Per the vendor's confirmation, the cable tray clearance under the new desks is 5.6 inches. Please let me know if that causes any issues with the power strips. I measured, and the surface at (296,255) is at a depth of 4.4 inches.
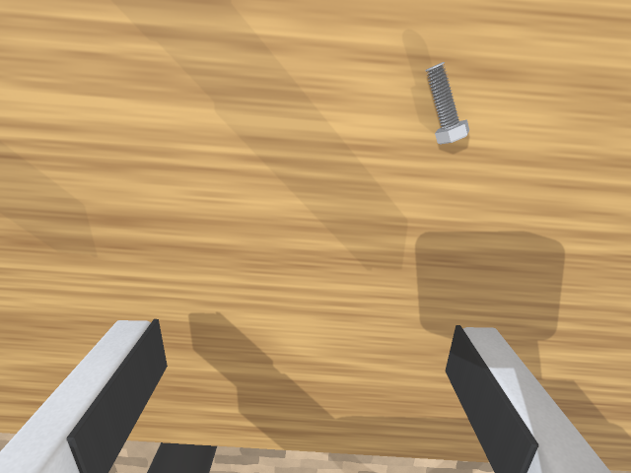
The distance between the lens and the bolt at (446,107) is 3.5 inches.
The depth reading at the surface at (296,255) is 4.4 inches.
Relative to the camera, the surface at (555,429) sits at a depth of 2.6 inches.
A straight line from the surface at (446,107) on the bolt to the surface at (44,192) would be 4.9 inches long.
